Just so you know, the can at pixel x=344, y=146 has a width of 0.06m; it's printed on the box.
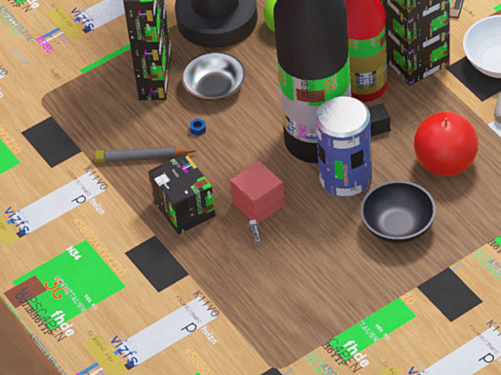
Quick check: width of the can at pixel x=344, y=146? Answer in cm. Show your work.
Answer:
Physical span = 6.0 cm (from the question)
No estimate is needed, so the answer is 6.0 cm.
